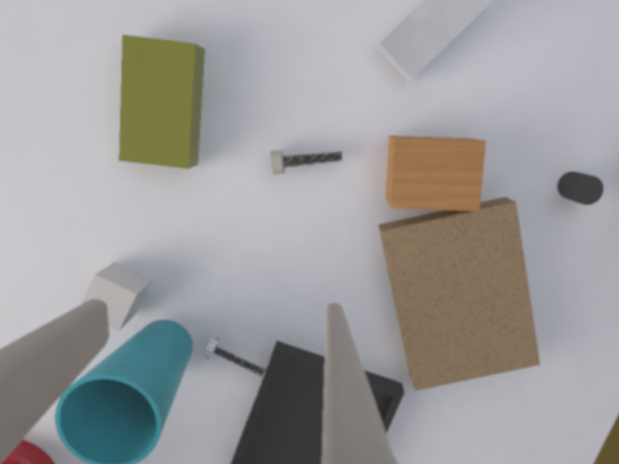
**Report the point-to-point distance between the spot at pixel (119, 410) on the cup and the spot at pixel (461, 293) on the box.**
Around 27.7 cm

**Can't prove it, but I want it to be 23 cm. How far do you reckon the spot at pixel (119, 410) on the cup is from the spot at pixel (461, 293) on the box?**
Around 27.7 cm

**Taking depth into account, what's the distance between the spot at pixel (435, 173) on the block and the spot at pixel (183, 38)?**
Around 21.7 cm

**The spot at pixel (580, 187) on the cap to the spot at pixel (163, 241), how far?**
Around 33.5 cm

